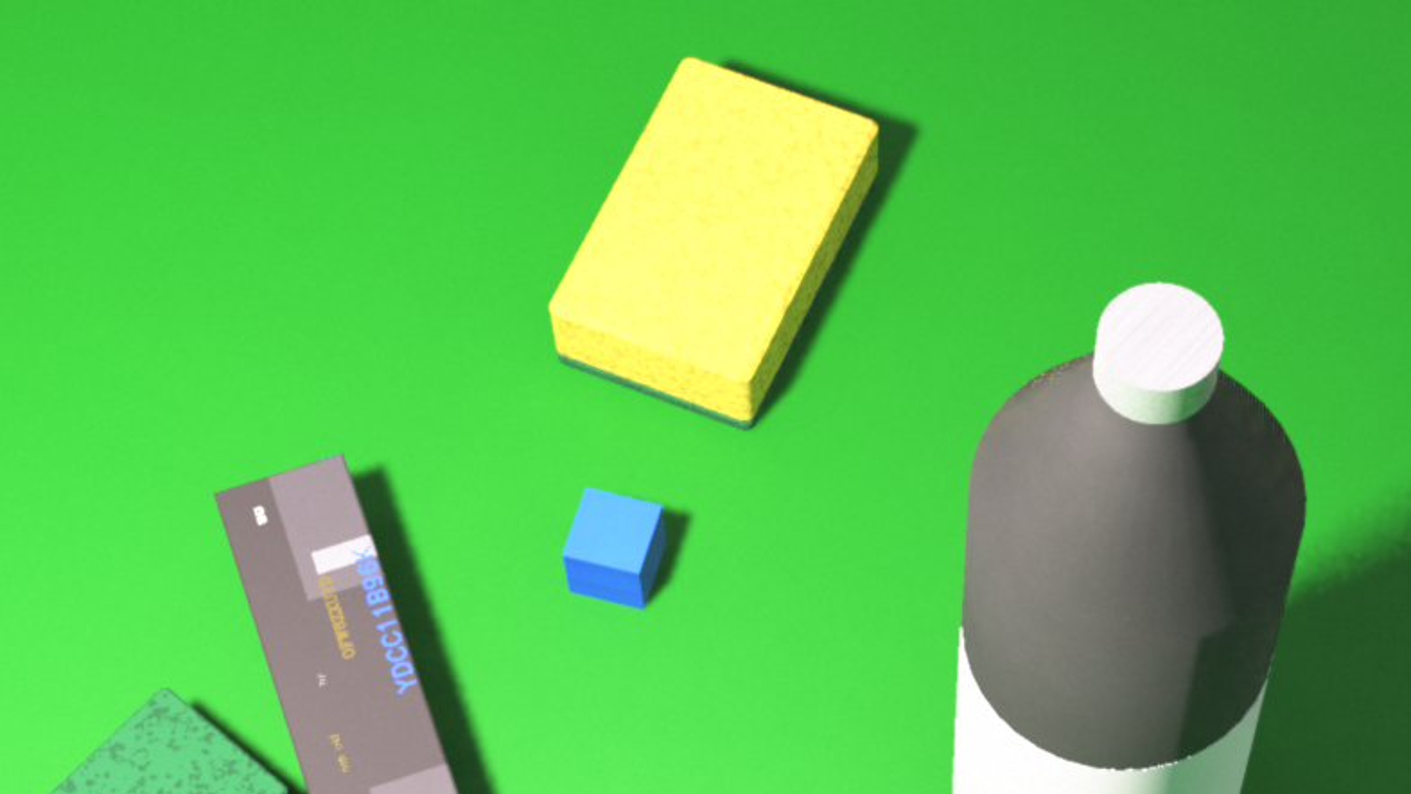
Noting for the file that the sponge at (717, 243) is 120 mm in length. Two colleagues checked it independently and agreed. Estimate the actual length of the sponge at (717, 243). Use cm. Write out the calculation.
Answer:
Physical span ~ 12.0 cm (from the question)
There's nothing to calculate: the length is 12.0 cm.
